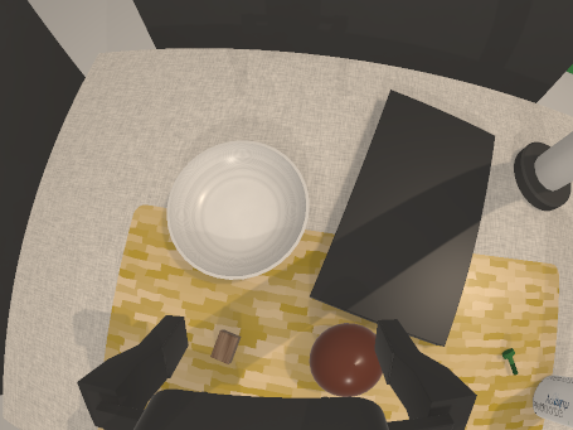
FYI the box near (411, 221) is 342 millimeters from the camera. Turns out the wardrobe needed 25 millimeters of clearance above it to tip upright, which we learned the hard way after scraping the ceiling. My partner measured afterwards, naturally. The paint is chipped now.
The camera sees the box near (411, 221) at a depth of 342 millimeters.
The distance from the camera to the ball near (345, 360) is 262 millimeters.
